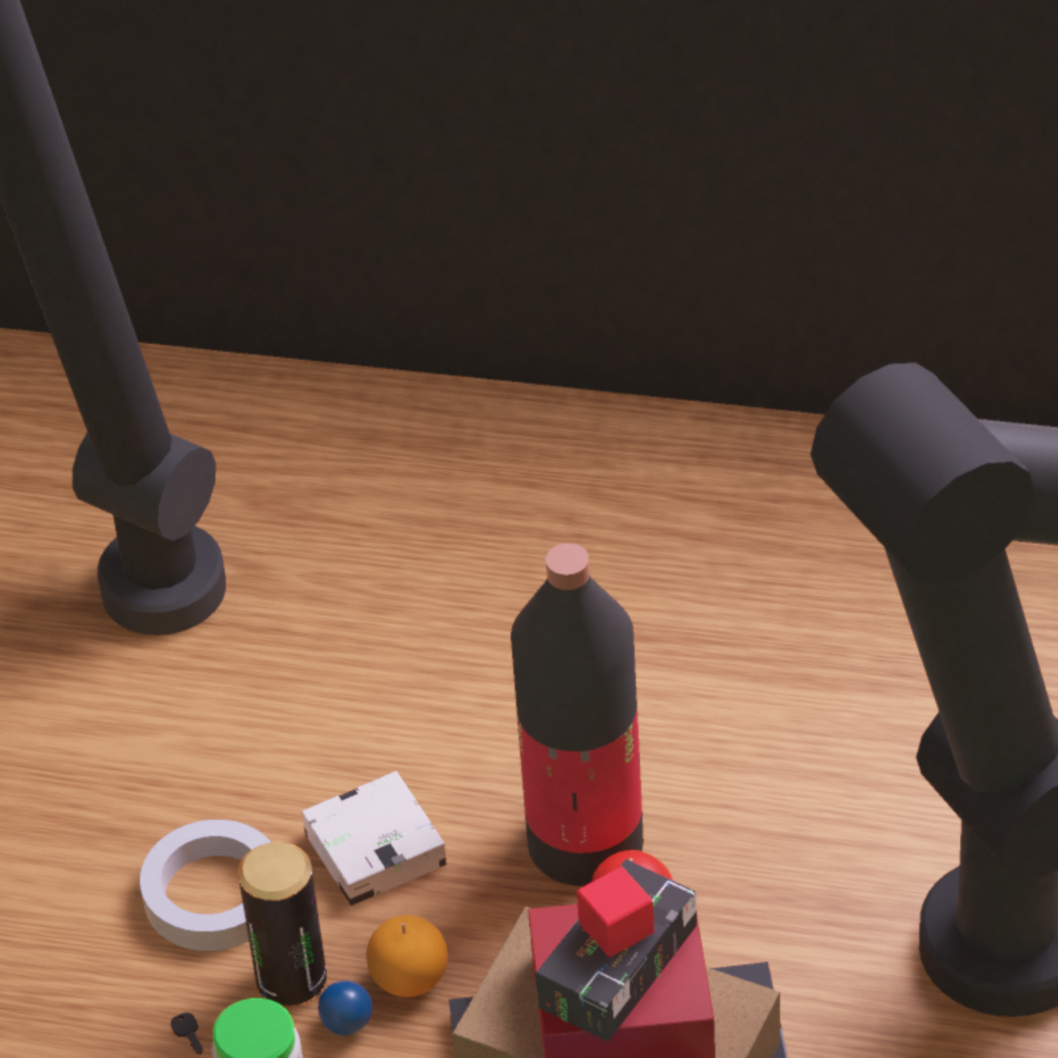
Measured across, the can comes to 0.05 m.
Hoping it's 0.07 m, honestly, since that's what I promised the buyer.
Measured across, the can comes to 0.05 m.
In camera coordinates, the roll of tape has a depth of 2.95 m.
